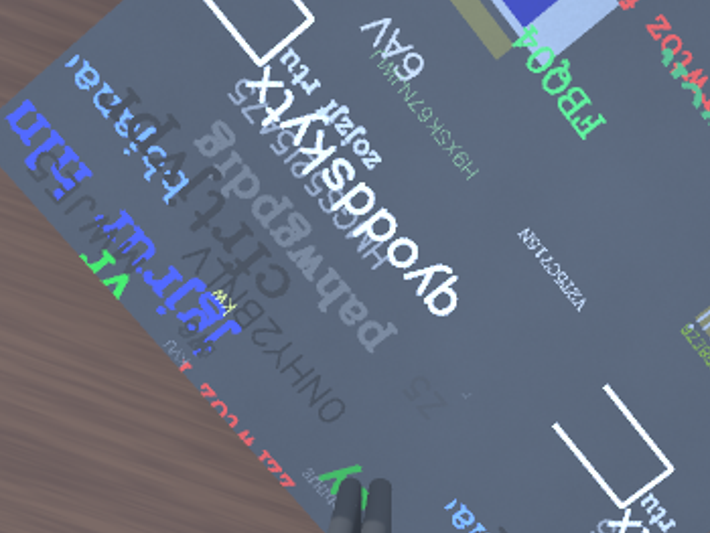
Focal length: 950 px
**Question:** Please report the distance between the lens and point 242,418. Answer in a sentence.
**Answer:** Along the camera's viewing axis, point 242,418 is 209 millimeters out.

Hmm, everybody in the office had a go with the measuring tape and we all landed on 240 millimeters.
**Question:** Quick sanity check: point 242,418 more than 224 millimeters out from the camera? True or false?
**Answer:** true

